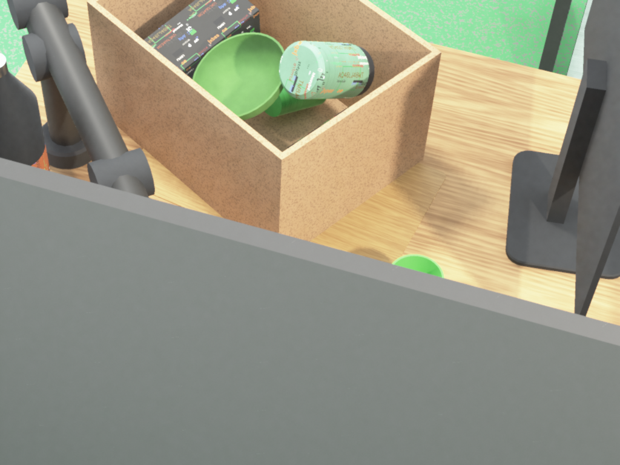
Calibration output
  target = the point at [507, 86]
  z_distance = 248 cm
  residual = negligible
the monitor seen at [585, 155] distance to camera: 211 cm
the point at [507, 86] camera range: 248 cm
